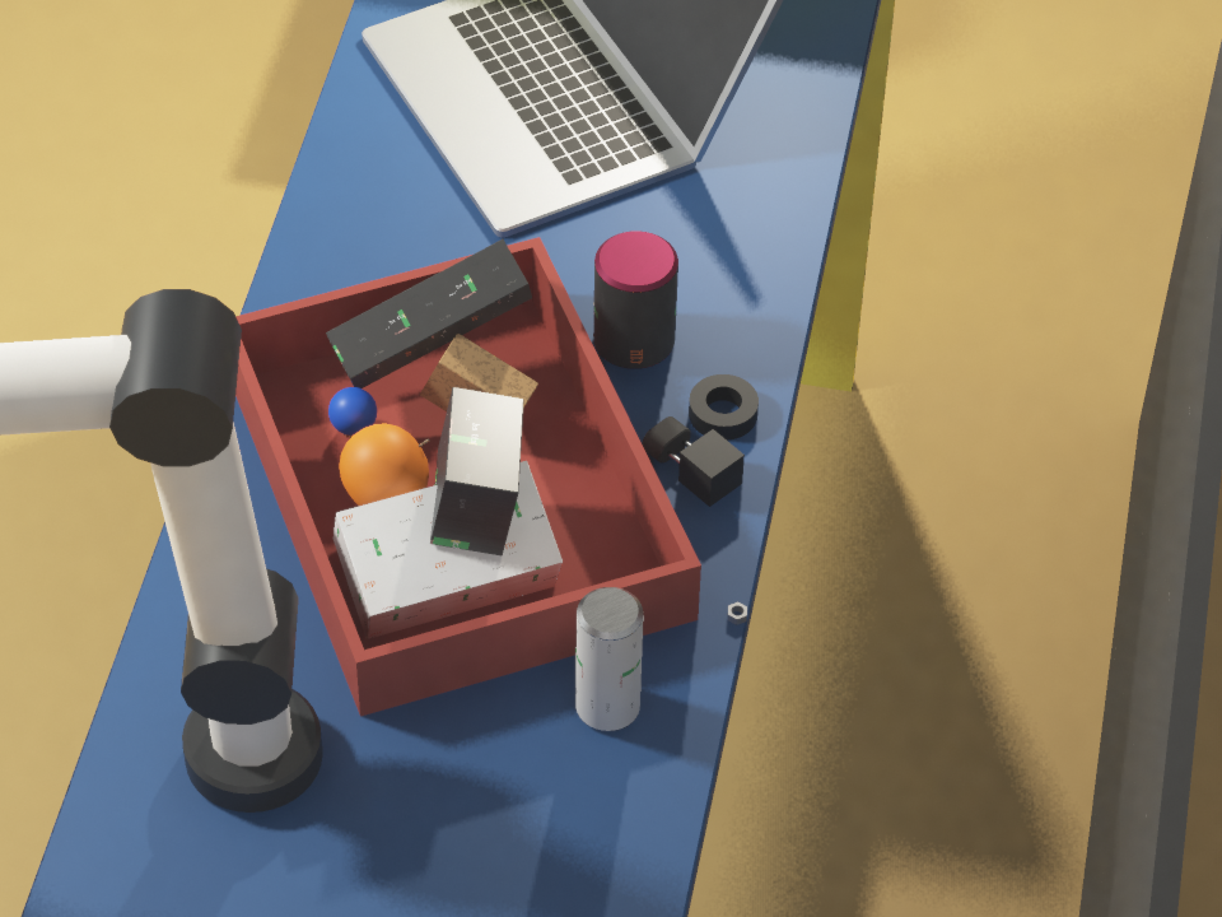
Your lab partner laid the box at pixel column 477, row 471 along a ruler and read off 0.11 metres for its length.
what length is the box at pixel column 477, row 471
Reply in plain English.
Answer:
No need to estimate: it's 0.11 metres.
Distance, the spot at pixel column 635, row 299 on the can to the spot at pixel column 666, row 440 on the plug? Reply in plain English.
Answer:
0.1 metres
